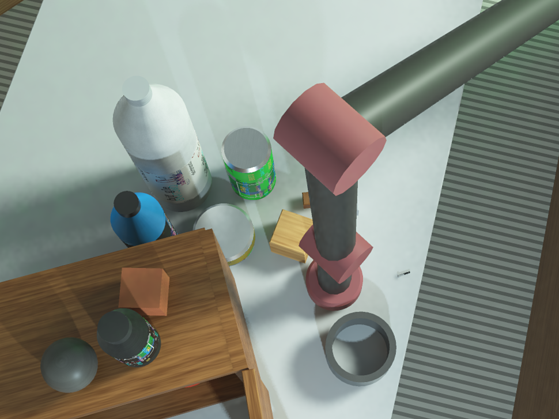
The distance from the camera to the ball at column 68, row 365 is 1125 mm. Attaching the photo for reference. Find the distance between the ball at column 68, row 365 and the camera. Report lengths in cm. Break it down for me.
Distance: about 112.5 cm (from the question)
Answer: 112.5 cm
